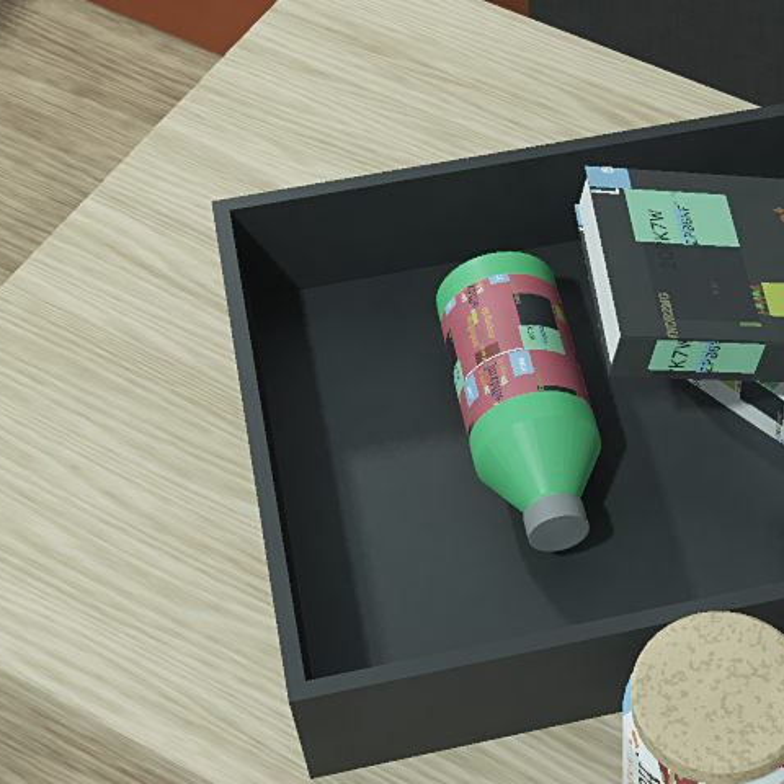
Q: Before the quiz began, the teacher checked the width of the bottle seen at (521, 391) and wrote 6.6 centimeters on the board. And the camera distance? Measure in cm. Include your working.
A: True size = 6.6 cm, as given
Edge pixels: (462, 417), (586, 386)
Size in pixels = √((586 - 462)² + (417 - 386)²) = 128 px
Focal length ≈ 1970 px
Distance from the camera = focal length × true size / size in pixels = 1970 × 6.6 / 128 = 101.6 cm
